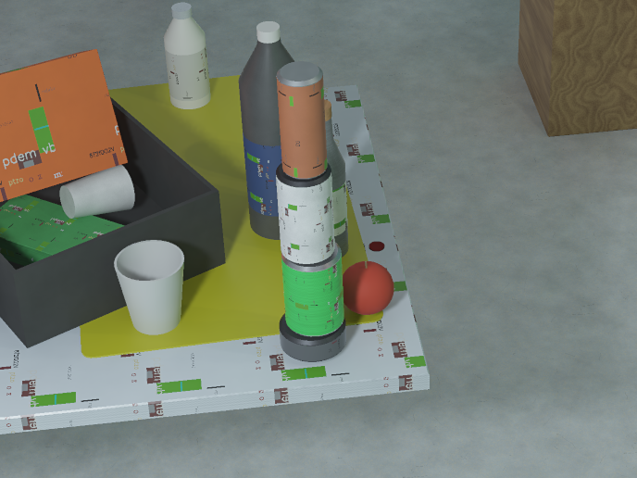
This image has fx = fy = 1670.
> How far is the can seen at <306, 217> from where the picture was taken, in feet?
6.5
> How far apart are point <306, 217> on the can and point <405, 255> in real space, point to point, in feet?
4.9
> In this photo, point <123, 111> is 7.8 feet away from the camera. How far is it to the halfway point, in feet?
3.9
